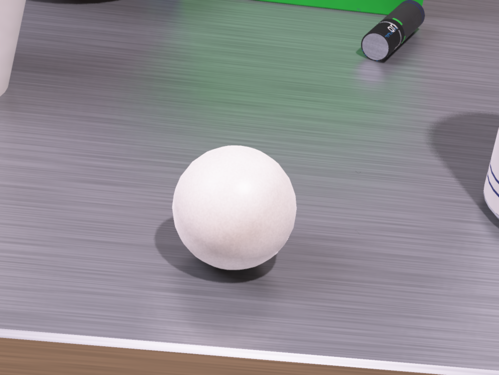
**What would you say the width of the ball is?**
about 0.042m

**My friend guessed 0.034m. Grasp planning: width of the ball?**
about 0.042m

